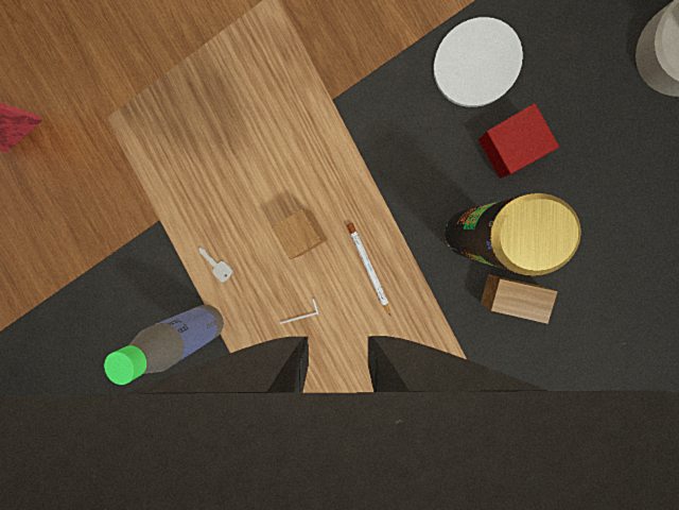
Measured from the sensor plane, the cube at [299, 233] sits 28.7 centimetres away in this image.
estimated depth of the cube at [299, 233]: 28.7 centimetres
